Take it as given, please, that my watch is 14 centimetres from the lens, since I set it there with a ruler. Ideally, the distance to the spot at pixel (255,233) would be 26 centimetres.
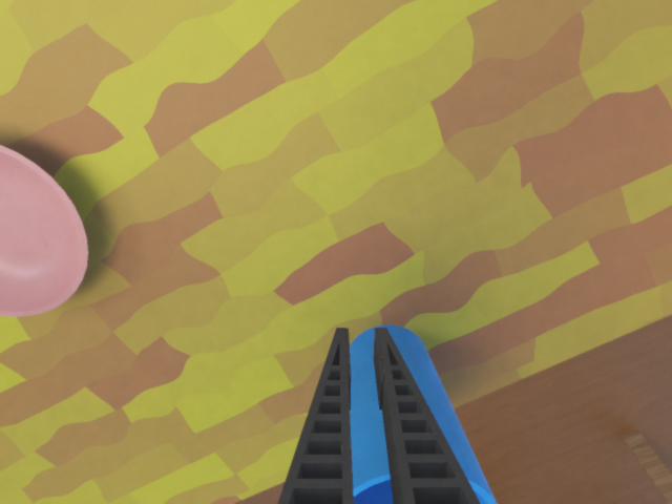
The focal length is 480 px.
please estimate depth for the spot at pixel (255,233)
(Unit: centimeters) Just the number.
25.9

